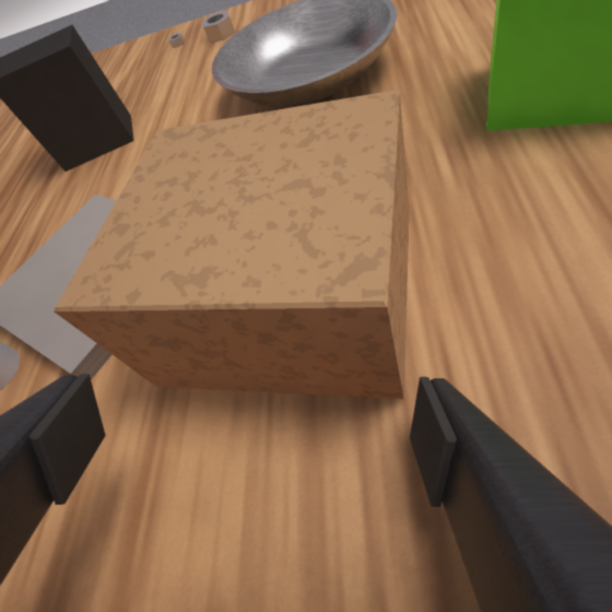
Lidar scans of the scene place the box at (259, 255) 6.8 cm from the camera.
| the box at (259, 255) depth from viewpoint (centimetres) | 6.8 |
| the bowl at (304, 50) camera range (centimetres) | 17.7 |
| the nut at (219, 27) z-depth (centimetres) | 21.1 |
